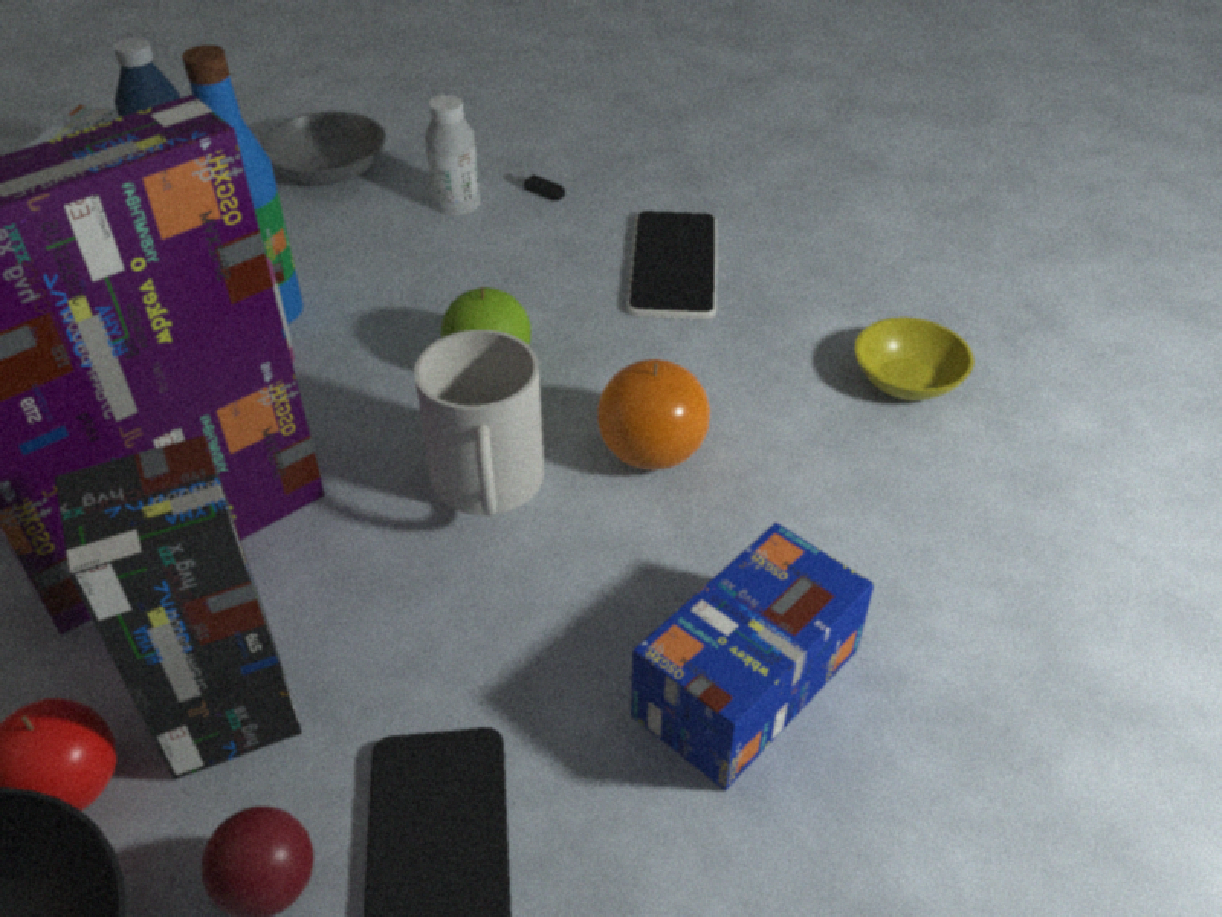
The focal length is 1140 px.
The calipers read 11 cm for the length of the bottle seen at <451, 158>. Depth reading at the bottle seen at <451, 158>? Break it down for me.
Actual size ≈ 11.0 cm (given)
Edges: (445, 95), (457, 213)
Apparent size = √((457 - 445)² + (213 - 95)²) = 119 px
Depth = focal length · actual size / apparent size = 1140 · 11.0 / 119 = 105.4 cm
